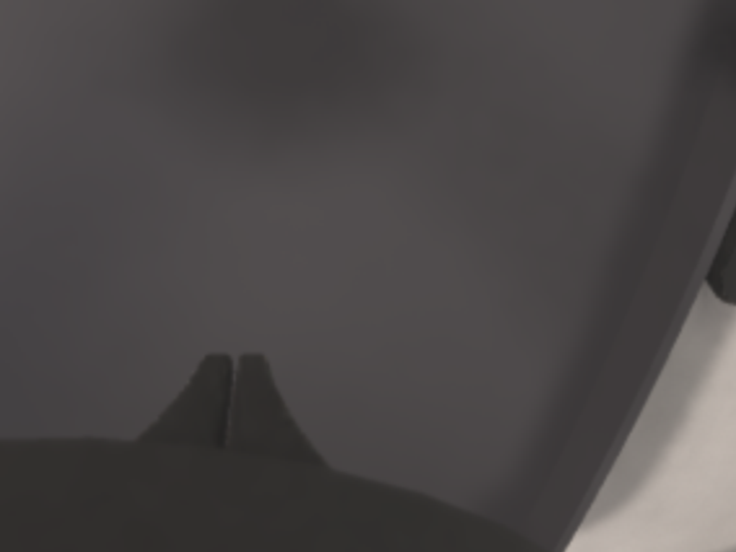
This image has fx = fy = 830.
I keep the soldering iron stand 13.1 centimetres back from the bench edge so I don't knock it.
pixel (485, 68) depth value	15.8 centimetres.
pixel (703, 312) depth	19.6 centimetres.
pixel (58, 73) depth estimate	15.3 centimetres.
